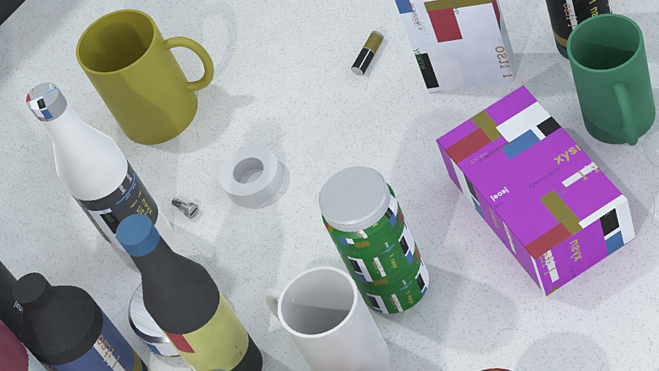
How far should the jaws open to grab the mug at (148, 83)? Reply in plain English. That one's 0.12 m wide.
The stated value is 0.12 m.
